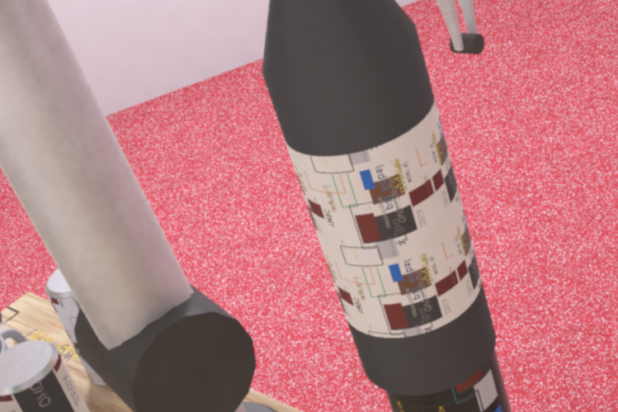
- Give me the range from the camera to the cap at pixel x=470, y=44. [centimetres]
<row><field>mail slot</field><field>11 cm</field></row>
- Roughly 96.5 cm from the viewpoint.
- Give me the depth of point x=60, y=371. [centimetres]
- Looks like 102.4 cm.
